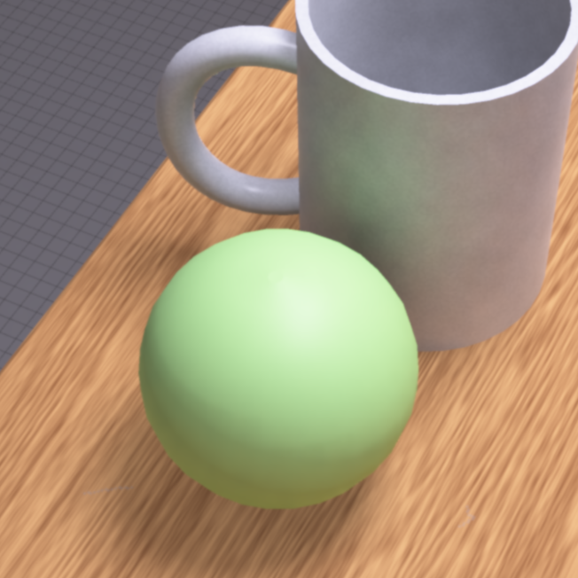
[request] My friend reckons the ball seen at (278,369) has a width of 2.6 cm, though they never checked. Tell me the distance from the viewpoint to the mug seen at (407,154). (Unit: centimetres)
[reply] It's 40.8 cm away.
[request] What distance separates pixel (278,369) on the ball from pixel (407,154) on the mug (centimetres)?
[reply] Around 6.3 cm, point to point.
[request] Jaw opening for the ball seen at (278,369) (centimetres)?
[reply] Probably around 6.5 cm.
